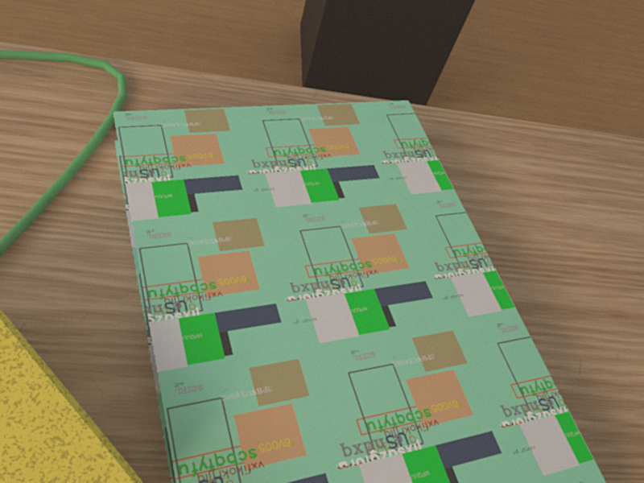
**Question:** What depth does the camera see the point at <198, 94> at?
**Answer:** 297 millimeters.

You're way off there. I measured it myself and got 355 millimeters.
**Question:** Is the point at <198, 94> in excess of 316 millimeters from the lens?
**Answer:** Yes.

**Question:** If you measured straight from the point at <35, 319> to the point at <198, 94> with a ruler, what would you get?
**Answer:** 156 millimeters.

